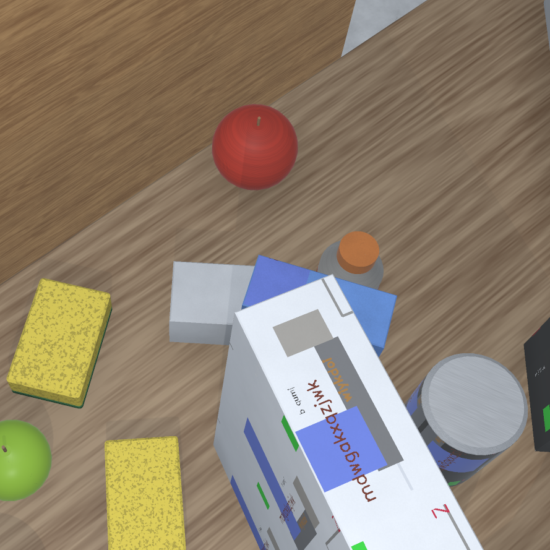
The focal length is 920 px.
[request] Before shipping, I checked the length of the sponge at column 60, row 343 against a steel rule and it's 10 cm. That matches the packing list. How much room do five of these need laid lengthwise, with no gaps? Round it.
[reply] 50 cm
